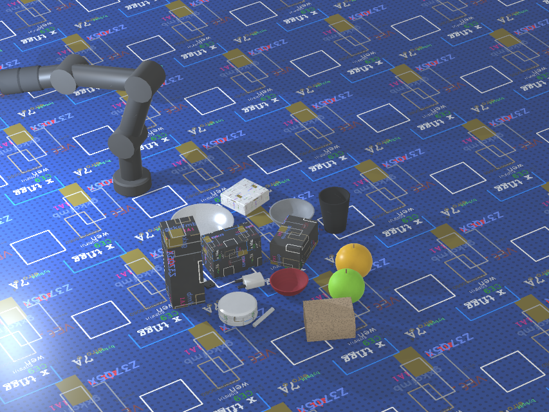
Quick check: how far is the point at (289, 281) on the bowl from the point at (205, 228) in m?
0.28

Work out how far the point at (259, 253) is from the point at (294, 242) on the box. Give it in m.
0.08

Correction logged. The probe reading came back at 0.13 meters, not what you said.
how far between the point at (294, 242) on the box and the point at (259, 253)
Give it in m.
0.13

